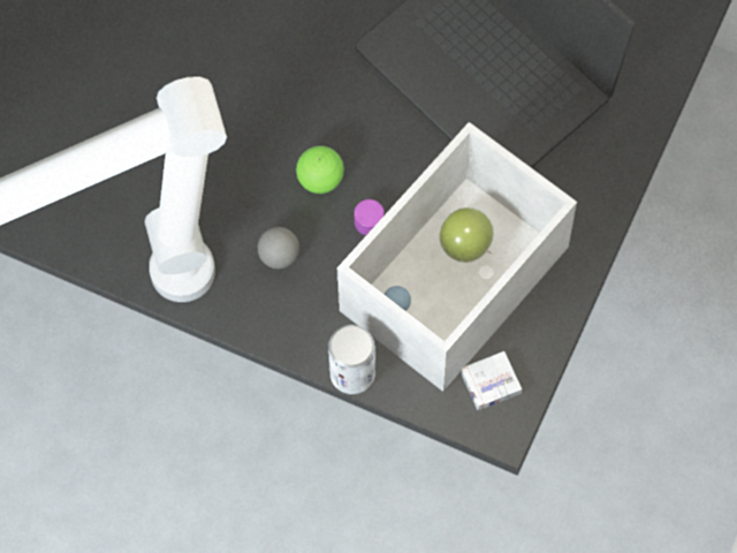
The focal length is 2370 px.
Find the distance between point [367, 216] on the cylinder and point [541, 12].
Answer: 0.43 m
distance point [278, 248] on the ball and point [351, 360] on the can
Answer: 0.24 m
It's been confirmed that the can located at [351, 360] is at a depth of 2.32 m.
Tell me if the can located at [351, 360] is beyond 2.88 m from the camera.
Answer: no
